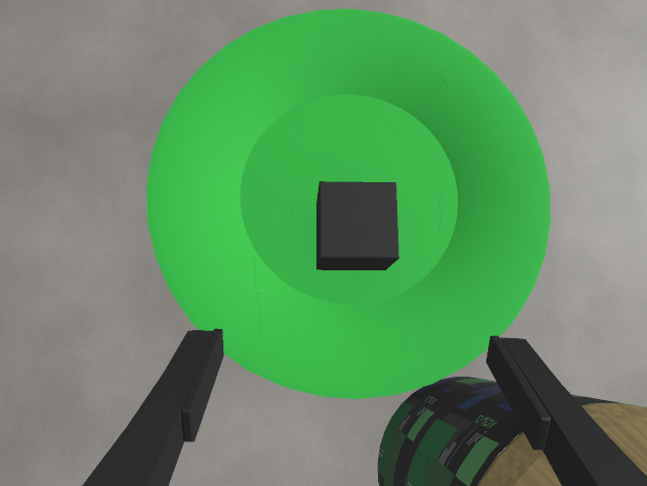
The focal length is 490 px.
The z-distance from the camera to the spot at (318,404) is 208 mm.
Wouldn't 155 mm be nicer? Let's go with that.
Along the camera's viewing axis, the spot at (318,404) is 208 mm out.
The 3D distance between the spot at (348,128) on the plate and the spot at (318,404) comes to 125 mm.
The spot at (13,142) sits 225 mm from the camera.
